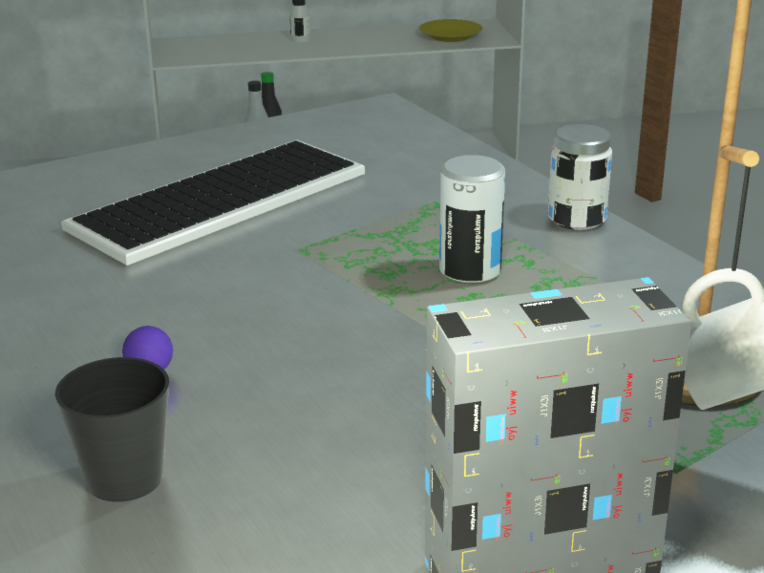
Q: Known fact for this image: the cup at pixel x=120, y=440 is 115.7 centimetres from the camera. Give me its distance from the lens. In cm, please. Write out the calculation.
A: Distance ≈ 115.7 cm (given)
There's nothing to calculate: the depth is 115.7 cm.
